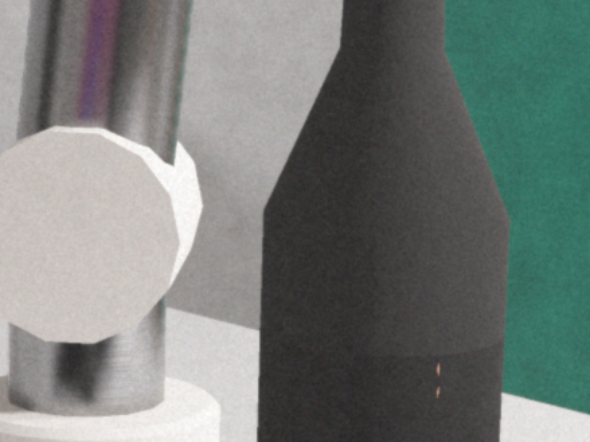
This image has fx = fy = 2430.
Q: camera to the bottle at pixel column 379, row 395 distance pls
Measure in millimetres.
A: 721 mm
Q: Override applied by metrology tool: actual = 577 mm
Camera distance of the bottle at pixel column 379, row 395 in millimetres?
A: 577 mm
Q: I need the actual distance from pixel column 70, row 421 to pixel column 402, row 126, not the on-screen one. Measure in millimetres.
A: 331 mm
